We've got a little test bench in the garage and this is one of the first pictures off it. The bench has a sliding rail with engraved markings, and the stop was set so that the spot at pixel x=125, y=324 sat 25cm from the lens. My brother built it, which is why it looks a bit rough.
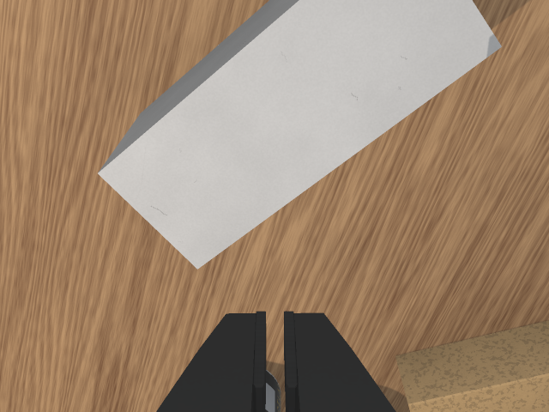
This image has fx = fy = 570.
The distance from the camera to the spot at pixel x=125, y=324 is 25cm.
